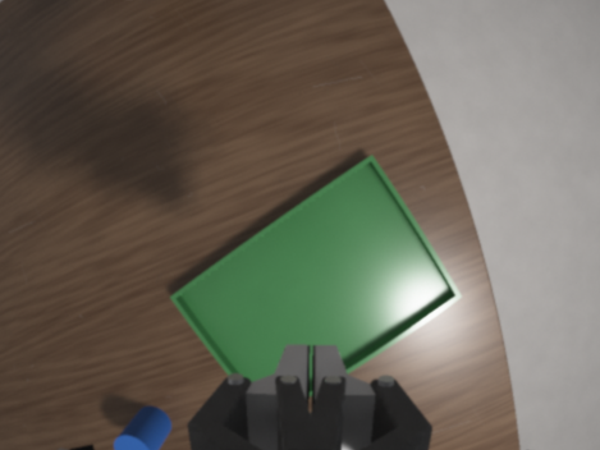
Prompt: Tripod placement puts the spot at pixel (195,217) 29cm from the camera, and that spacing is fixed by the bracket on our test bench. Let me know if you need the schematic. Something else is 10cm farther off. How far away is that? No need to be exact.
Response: 39cm

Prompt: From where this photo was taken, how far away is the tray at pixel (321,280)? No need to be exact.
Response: 29cm

